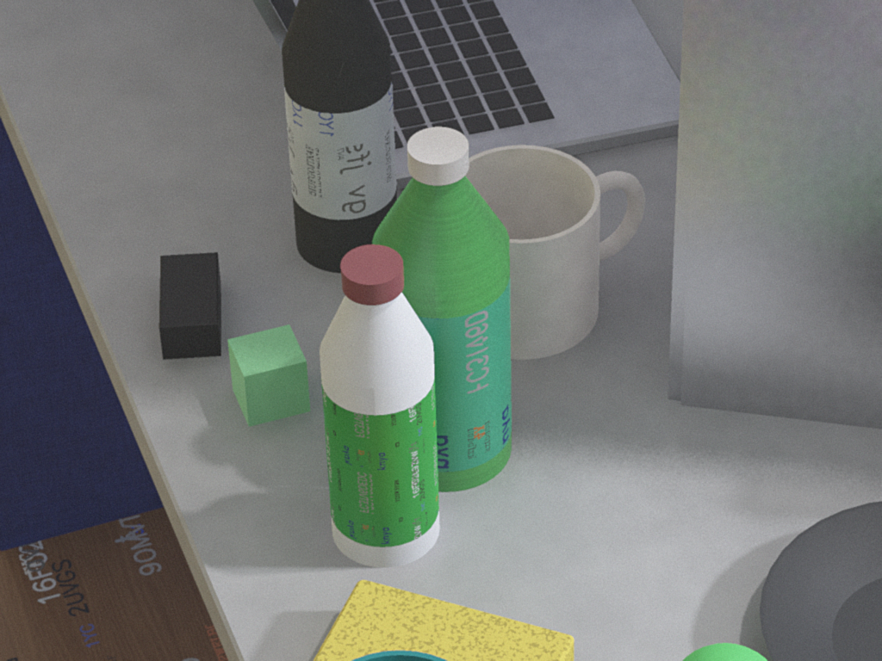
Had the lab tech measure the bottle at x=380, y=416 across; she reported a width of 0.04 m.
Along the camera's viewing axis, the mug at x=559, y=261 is 1.09 m out.
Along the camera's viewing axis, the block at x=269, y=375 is 1.08 m out.
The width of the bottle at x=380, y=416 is 0.04 m.
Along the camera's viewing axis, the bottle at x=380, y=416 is 0.98 m out.
